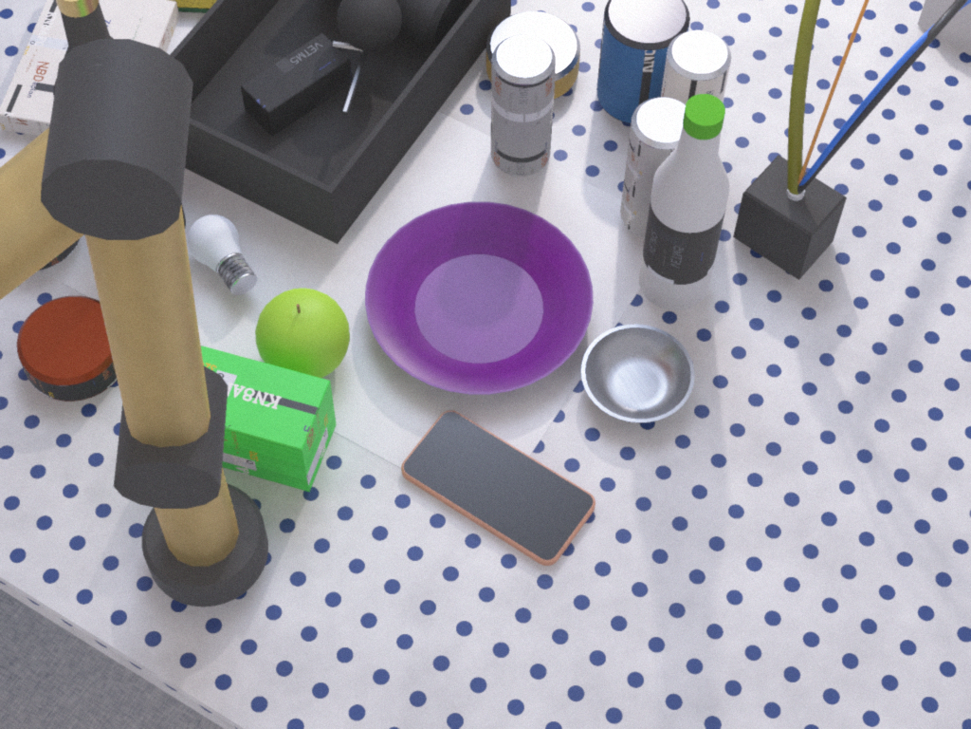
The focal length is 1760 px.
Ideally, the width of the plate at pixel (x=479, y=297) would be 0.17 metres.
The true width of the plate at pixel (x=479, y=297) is 0.19 metres.
